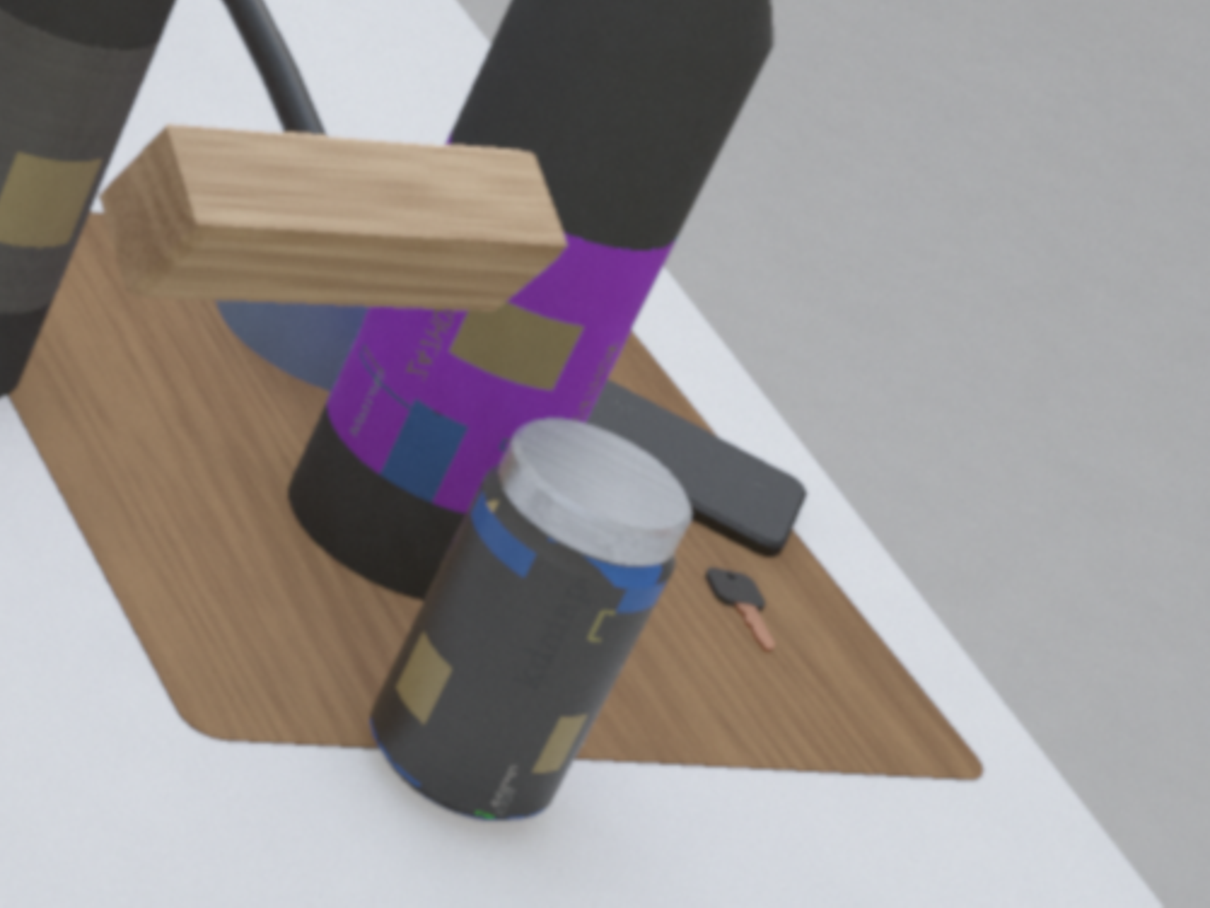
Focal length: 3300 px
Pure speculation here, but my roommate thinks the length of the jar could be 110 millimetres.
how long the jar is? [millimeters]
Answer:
About 133 millimetres.
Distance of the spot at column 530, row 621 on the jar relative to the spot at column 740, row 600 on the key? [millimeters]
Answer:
About 253 millimetres.
